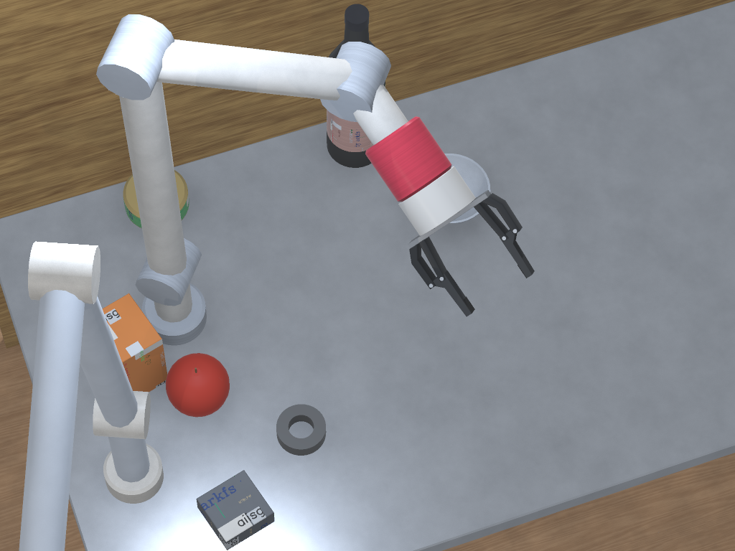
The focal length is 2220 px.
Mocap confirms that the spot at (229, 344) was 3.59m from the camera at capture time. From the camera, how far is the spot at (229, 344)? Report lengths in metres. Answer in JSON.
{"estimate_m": 3.59}

